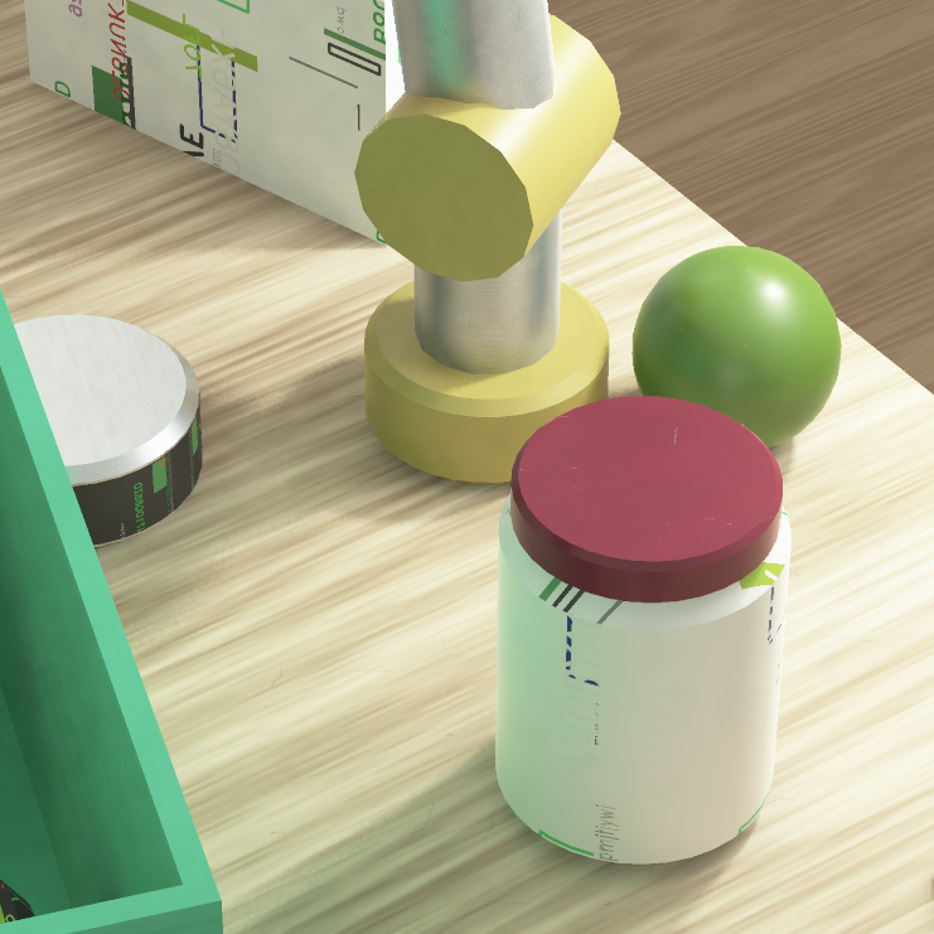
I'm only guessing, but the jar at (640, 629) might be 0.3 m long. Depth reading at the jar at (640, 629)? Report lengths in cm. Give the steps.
True size ≈ 13.3 cm
Edges: (619, 863), (655, 398)
Size in the image = √((655 − 619)² + (863 − 398)²) = 466 px
Focal length ≈ 3870 px
Distance from the camera = focal length × true size ÷ size in the image = 3870 × 13.3 ÷ 466 = 110.5 cm
